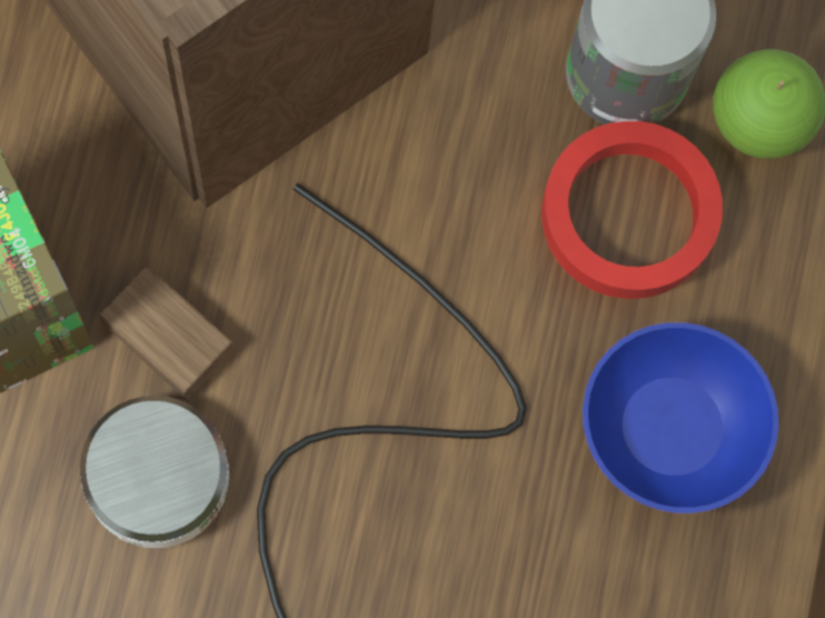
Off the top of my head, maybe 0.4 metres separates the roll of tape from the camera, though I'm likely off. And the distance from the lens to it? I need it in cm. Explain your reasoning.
True size ≈ 10.2 cm
Opposite edges: (555, 164), (706, 255)
Apparent size = √((706 - 555)² + (255 - 164)²) = 176 px
Focal length ≈ 2360 px
Depth = focal length · true size / apparent size = 2360 · 10.2 / 176 = 136.8 cm
